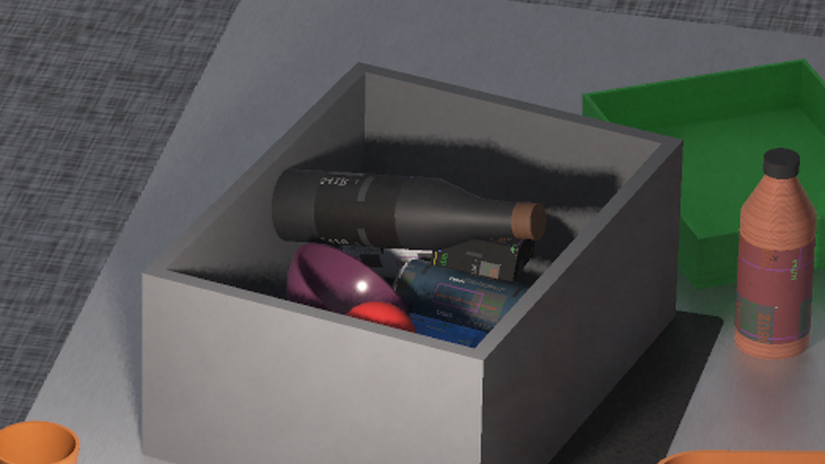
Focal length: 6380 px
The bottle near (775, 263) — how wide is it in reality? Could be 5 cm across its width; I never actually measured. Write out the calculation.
Depth ~ 529.3 cm
Opposite edges: (739, 252), (813, 255)
Size in pixels = sqrt((813 - 739)**2 + (255 - 252)**2) = 74 px
True size = depth * size in pixels / focal length = 529.3 * 74 / 6380 = 6.1 cm
